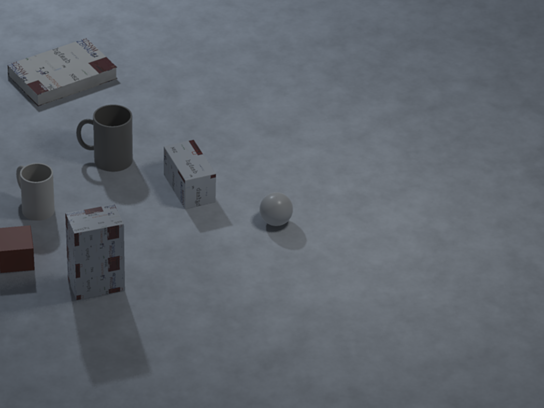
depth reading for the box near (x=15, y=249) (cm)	387
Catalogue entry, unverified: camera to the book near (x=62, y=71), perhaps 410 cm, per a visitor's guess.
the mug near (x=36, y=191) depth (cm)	398
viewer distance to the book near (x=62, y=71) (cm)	439
